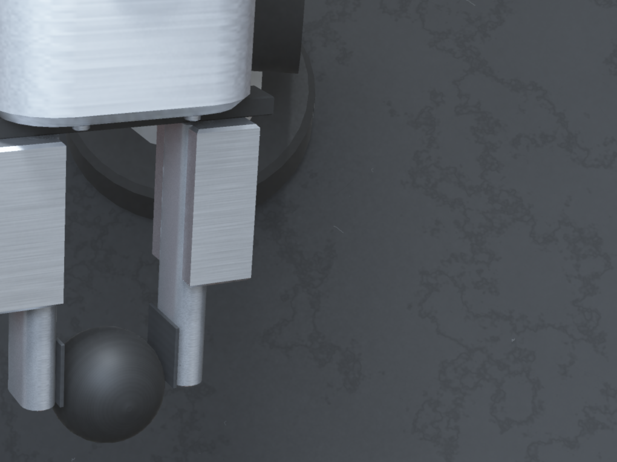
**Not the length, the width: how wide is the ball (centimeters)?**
About 3.1 centimeters across.

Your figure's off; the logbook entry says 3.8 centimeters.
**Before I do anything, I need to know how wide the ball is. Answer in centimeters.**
3.8 centimeters

